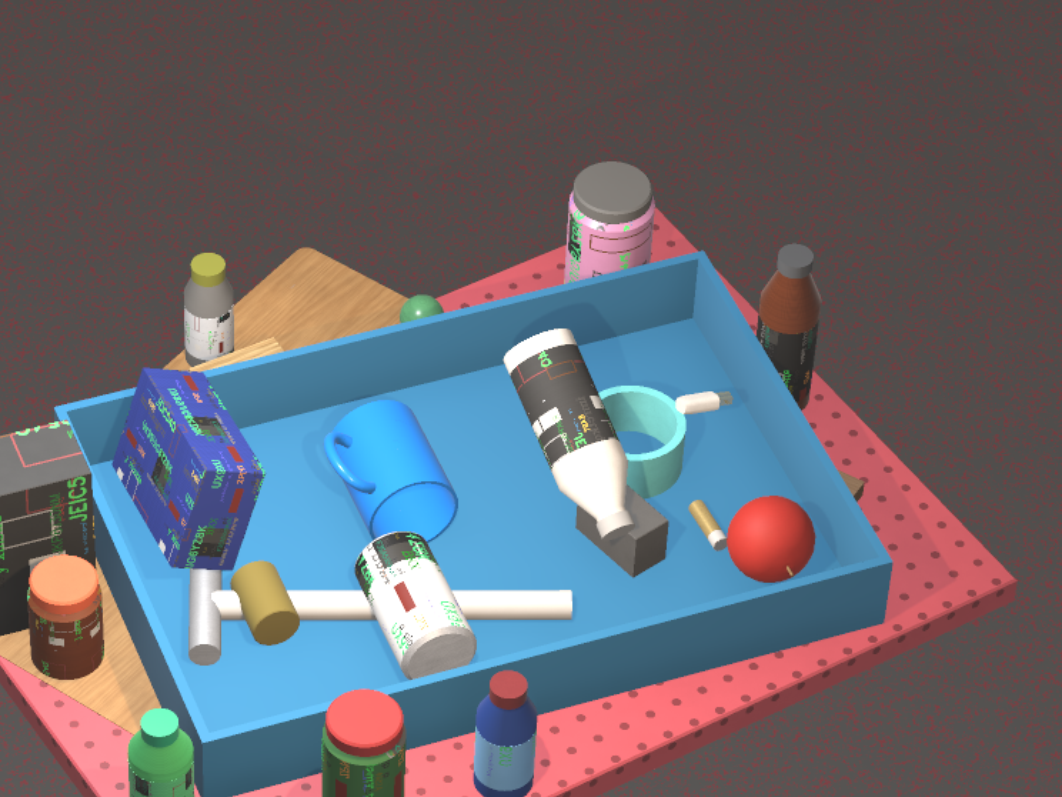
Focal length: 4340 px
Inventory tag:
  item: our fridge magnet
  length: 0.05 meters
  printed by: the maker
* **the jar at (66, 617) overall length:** 0.1 meters
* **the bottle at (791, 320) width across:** 0.05 meters
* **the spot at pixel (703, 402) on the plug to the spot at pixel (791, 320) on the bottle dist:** 0.1 meters
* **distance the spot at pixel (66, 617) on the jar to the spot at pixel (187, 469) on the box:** 0.17 meters
